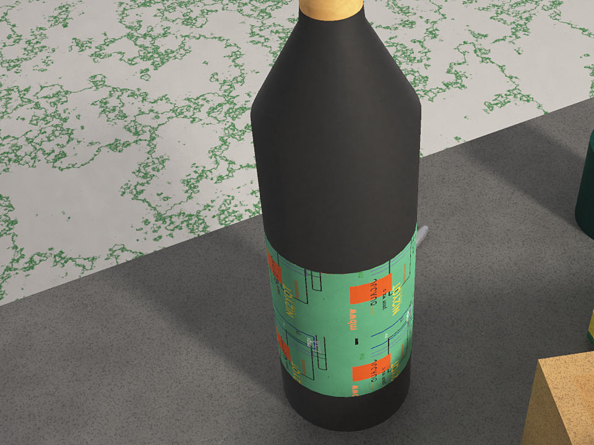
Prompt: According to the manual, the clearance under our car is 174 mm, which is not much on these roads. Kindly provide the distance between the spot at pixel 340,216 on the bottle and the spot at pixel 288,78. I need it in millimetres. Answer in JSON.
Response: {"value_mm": 75}

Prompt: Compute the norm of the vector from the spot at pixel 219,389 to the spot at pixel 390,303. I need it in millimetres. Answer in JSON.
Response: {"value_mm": 167}

